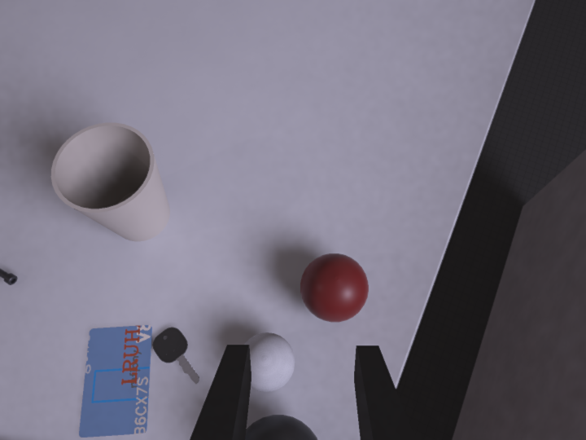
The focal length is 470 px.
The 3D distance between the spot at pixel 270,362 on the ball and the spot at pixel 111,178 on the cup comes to 21.8 cm.
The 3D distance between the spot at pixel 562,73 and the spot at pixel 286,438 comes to 162.7 cm.
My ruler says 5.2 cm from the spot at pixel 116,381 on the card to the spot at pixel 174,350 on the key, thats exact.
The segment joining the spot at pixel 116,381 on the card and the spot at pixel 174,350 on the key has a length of 5.2 cm.
